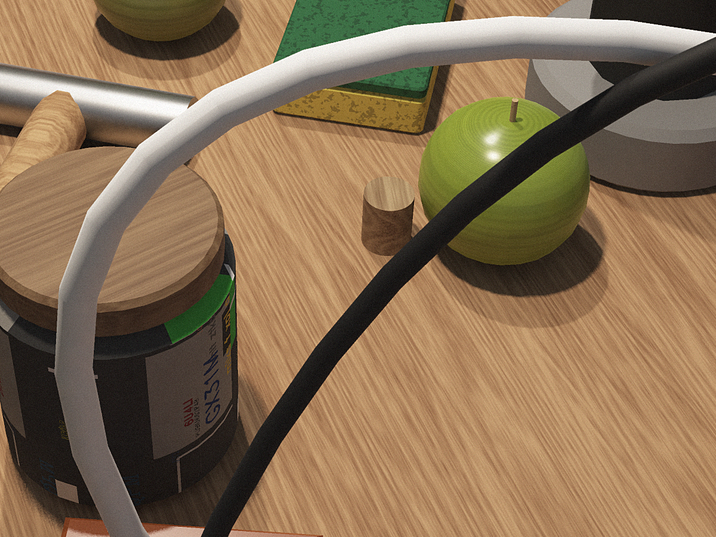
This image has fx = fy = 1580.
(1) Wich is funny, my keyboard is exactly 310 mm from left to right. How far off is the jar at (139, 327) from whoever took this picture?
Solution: 494 mm.
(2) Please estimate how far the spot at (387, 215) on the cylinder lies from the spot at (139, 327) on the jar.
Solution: 168 mm.
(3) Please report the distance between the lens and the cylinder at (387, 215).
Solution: 636 mm.
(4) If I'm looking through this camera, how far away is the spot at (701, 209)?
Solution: 680 mm.
